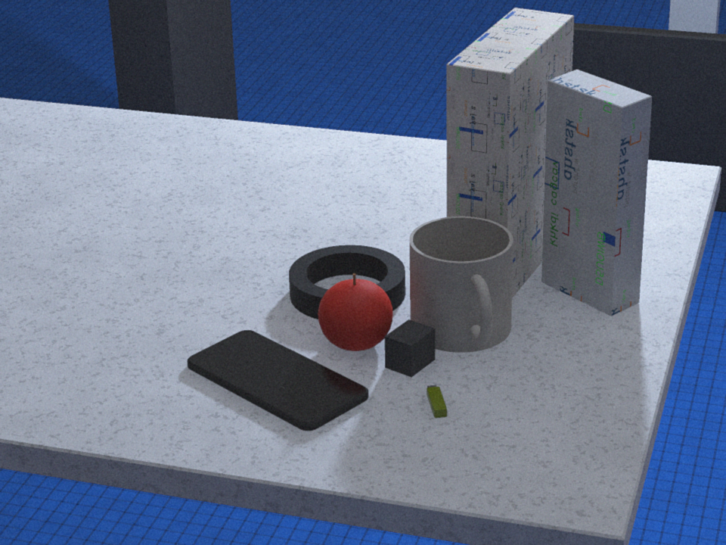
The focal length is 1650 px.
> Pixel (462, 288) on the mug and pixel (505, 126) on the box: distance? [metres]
0.15
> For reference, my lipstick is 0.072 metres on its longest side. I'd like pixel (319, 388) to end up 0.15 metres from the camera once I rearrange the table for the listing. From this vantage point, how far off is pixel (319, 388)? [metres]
1.37
